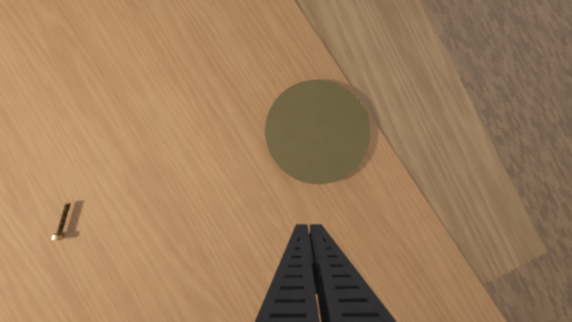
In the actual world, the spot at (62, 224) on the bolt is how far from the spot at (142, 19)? Somewhere around 185 mm.
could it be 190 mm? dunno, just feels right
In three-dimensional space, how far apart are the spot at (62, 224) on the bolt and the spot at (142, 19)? ~185 mm
